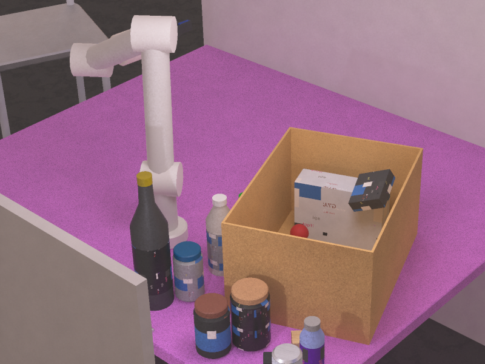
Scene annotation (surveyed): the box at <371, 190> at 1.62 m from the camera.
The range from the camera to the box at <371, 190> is 1.62 m.
